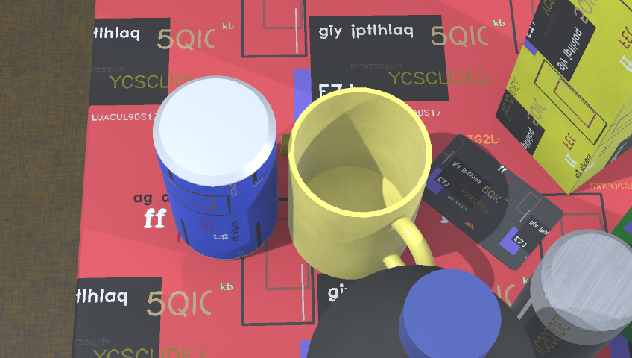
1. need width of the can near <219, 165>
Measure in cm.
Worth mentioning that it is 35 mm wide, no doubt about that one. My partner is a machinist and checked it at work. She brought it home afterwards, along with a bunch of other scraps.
3.5
